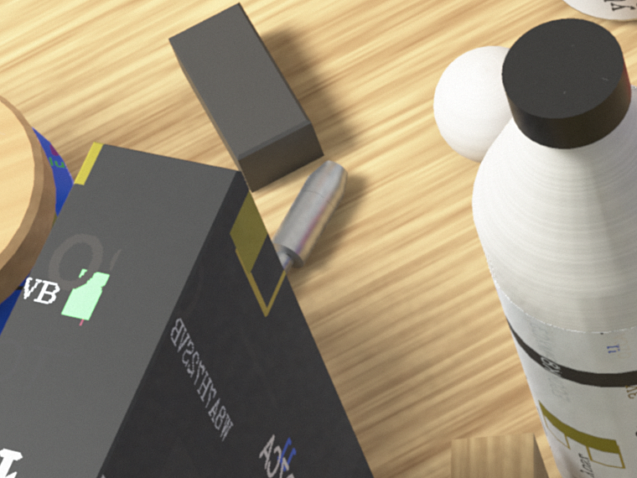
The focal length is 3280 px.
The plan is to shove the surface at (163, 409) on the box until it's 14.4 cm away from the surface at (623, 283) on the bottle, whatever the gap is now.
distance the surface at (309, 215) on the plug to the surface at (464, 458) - 11.9 cm
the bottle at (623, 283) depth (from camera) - 81.6 cm
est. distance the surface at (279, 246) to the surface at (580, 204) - 19.3 cm
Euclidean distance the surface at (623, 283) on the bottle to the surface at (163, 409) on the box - 12.5 cm
